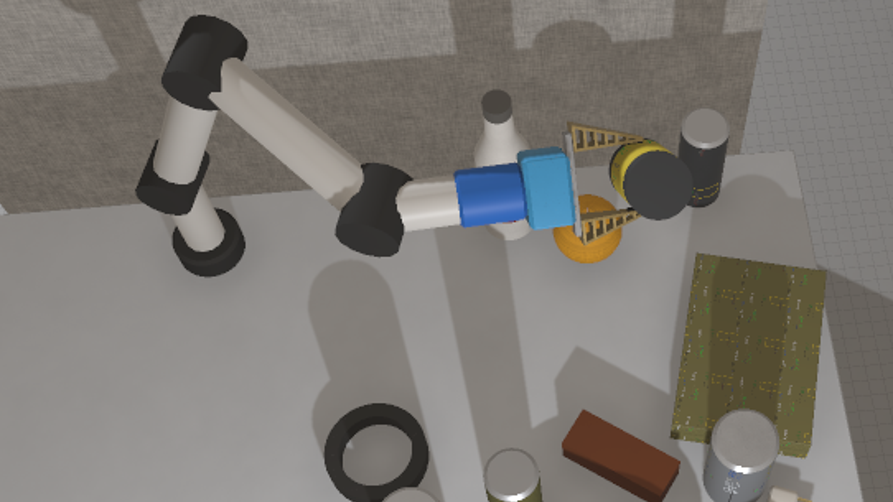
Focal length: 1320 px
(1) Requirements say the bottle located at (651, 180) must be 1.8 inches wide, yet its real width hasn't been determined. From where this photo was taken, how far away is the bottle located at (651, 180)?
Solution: 44.2 inches.
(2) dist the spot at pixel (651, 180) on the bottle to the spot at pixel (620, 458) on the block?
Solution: 13.8 inches.
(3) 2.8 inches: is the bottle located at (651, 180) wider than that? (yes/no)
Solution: No.
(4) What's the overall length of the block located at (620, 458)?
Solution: 4.6 inches.
